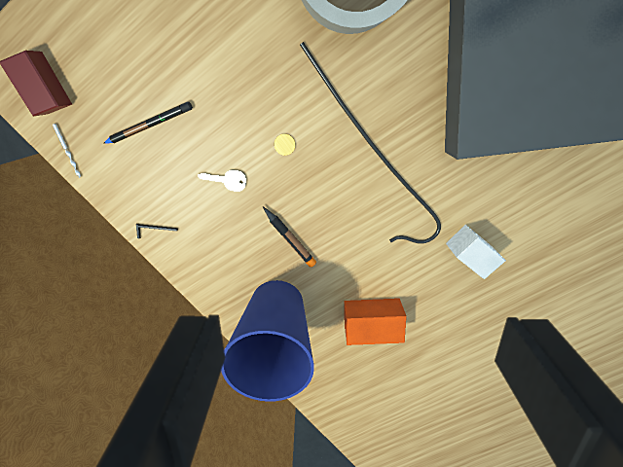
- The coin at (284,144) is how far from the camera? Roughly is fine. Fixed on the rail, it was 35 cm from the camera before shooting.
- 35 cm
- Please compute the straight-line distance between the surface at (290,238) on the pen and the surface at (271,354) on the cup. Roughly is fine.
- 13 cm
